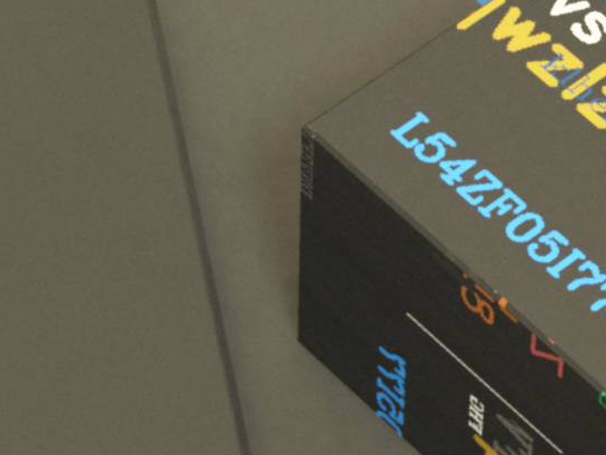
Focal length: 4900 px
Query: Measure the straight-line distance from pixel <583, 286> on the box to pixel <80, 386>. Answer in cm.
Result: approx. 9.8 centimetres
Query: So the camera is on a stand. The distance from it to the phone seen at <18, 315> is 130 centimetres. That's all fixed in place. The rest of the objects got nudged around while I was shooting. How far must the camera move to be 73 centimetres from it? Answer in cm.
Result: 57 centimetres
